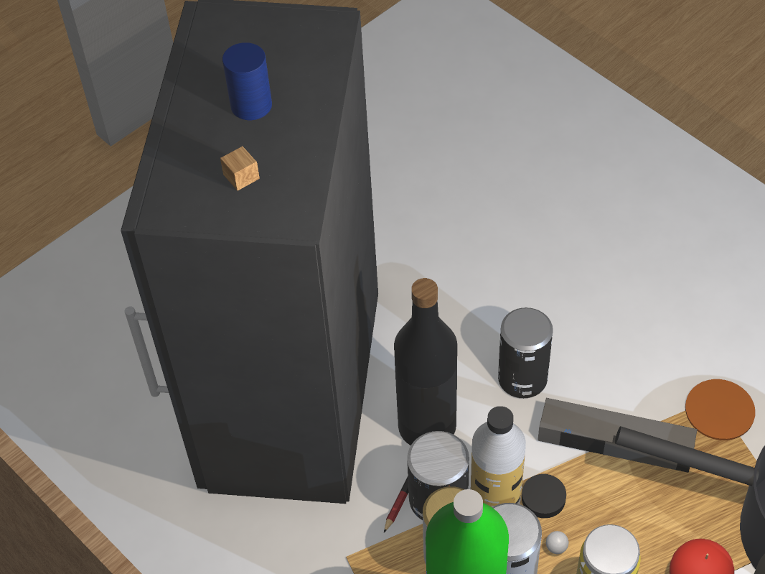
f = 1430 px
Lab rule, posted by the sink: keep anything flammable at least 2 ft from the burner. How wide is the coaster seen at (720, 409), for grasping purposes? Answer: 0.3 ft
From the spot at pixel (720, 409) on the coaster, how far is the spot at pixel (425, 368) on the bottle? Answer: 1.4 ft
